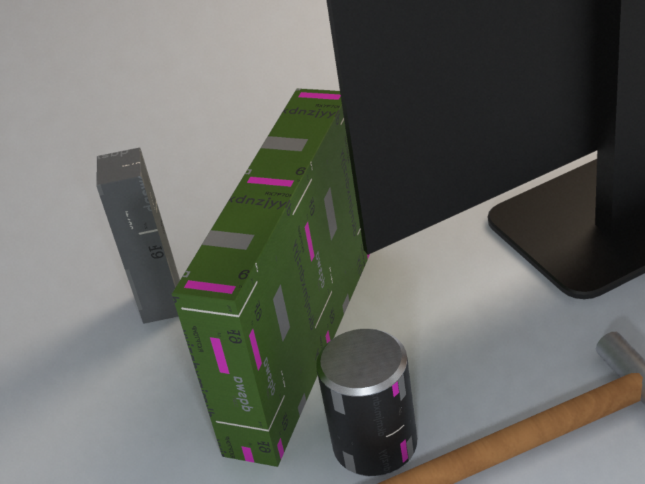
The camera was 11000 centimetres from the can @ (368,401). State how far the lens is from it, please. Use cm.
It looks closer to 84.5 centimetres, so I'd double-check that 11000 centimetres.

